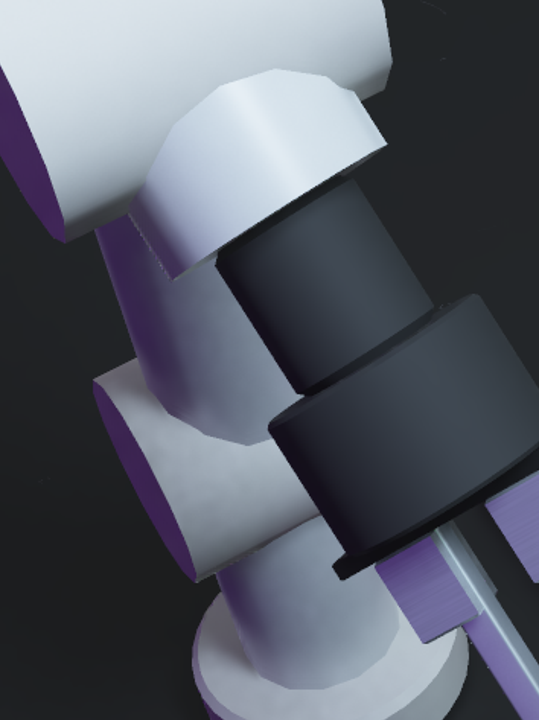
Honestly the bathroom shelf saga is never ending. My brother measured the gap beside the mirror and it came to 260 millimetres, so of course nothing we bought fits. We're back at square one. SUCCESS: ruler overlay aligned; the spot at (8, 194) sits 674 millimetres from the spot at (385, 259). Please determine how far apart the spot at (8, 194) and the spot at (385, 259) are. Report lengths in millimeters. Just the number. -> 674
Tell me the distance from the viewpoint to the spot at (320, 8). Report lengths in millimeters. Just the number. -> 538
